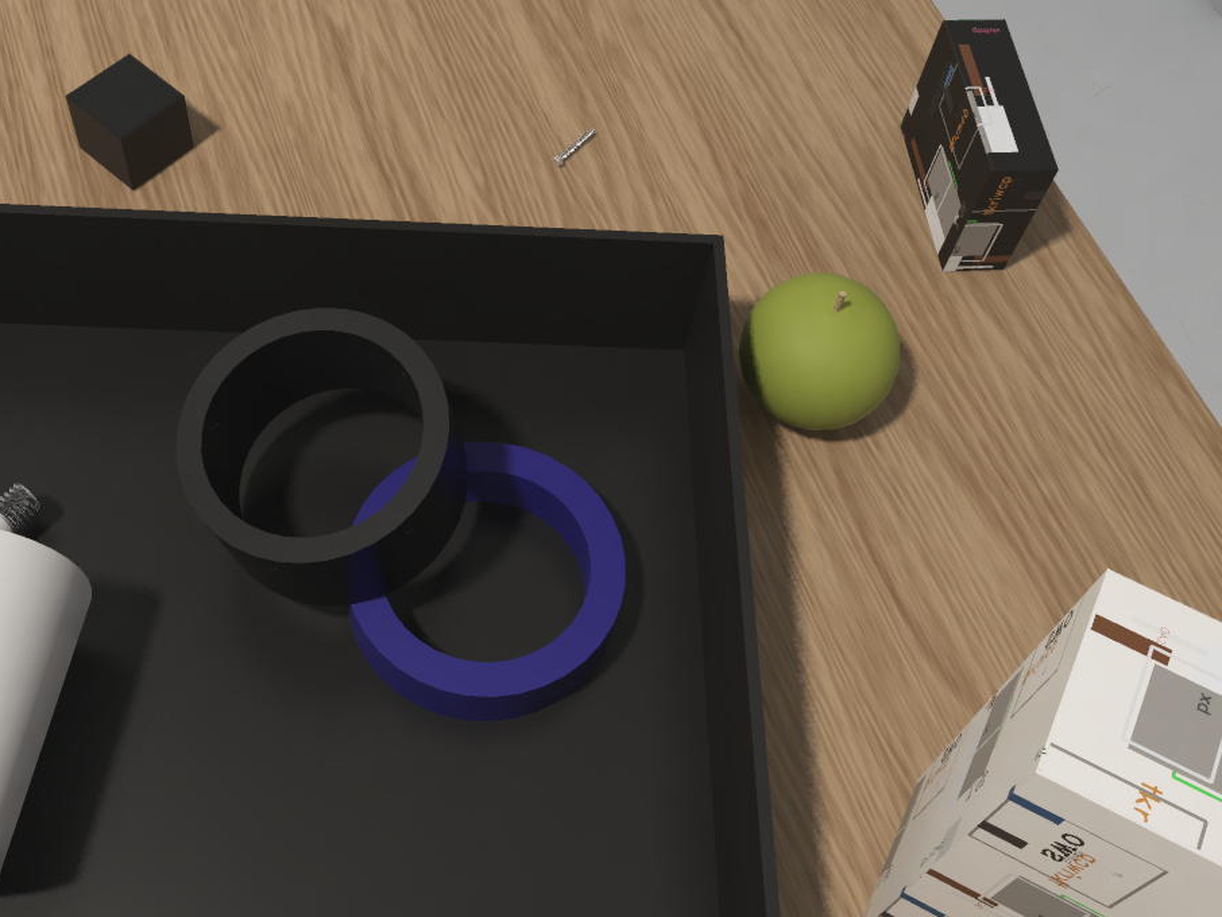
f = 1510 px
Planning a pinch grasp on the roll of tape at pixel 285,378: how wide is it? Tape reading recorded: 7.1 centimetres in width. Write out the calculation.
Real span ≈ 7.1 cm (from the question)
There's nothing to calculate: the width is 7.1 cm.
